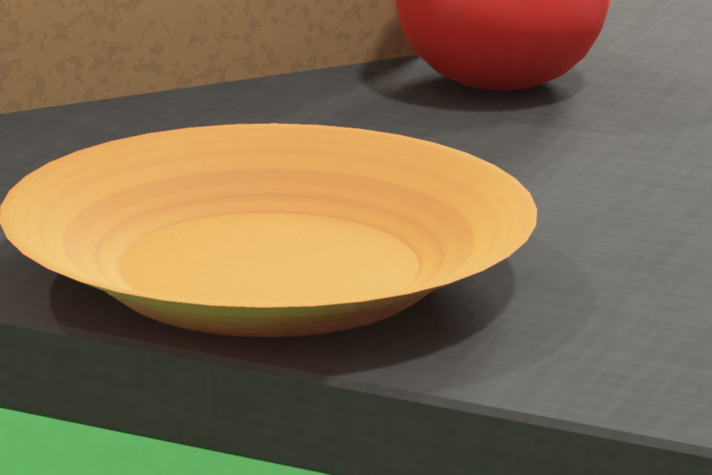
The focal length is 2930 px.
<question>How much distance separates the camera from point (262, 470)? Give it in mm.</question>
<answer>2843 mm.</answer>
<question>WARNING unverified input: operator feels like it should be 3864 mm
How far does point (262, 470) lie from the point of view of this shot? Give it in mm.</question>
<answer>2843 mm.</answer>
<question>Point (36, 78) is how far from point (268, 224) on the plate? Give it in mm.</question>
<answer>154 mm.</answer>
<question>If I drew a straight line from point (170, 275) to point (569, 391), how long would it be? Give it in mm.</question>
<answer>136 mm.</answer>
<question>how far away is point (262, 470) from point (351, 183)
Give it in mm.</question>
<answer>1933 mm.</answer>
